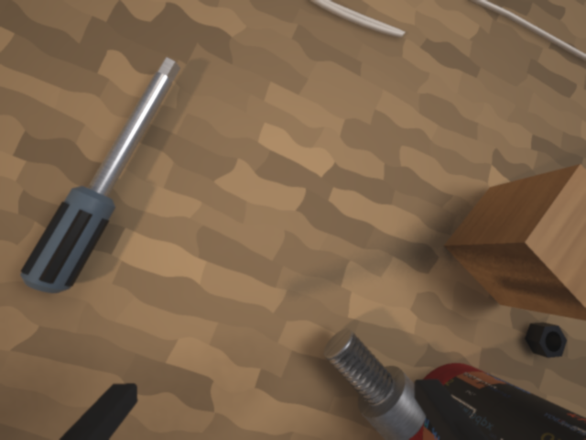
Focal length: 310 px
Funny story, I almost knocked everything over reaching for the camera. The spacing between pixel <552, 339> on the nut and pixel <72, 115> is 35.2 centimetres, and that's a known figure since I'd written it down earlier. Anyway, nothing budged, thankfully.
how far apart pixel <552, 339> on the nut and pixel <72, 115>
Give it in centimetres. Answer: Straight line: 35.2 centimetres.
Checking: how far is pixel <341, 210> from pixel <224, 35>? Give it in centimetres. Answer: 13.8 centimetres
